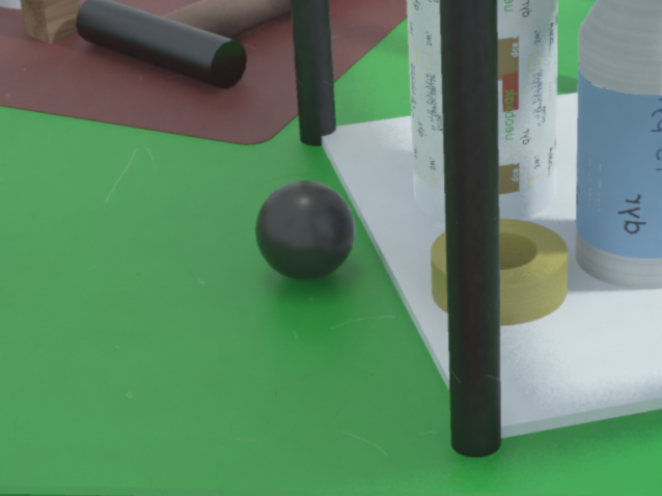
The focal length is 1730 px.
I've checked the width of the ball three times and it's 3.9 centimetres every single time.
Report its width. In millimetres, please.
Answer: 39 mm
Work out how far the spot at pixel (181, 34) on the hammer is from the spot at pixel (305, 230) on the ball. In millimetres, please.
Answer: ~234 mm
